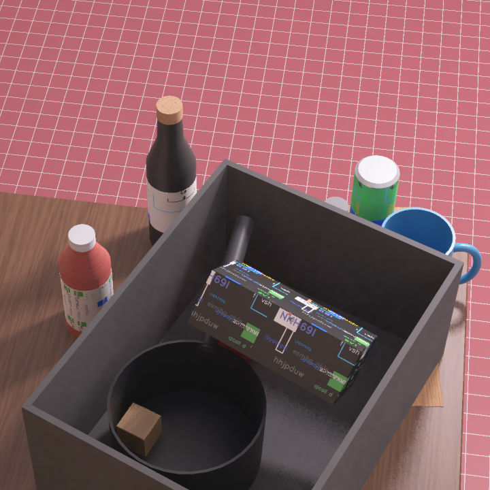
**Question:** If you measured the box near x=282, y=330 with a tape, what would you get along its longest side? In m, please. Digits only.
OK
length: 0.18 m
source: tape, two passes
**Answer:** 0.18

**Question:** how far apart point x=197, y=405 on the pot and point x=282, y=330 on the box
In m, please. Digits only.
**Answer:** 0.2

